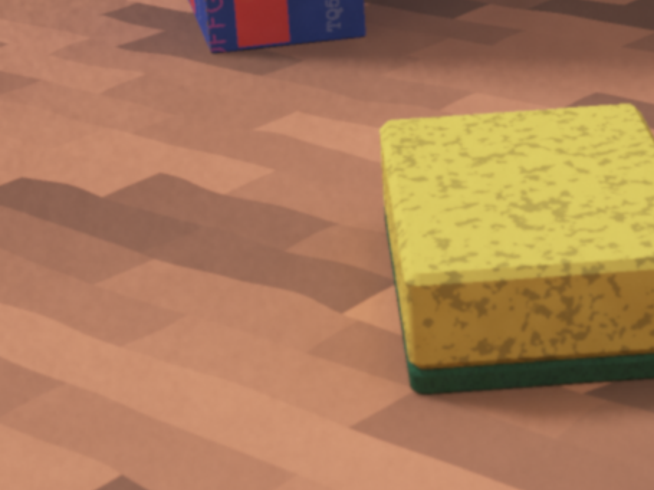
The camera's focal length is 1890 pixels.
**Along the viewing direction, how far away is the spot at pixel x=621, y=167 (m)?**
0.457m.

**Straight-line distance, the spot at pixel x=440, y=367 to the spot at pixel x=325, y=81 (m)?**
0.233m.

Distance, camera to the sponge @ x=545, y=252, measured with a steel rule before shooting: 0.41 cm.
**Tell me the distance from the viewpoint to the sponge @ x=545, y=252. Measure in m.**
0.41 cm can't be right. It looks like about 0.412m.

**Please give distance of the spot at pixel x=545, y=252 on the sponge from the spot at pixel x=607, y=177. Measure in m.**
0.047m.

